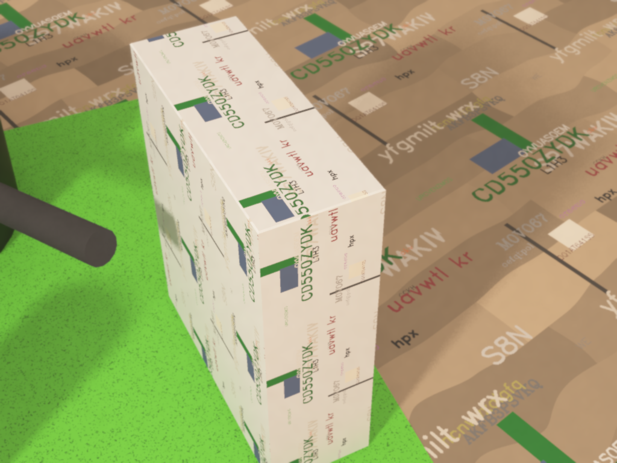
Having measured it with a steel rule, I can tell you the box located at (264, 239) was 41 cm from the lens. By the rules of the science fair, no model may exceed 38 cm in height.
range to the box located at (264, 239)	41 cm.
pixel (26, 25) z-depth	91 cm.
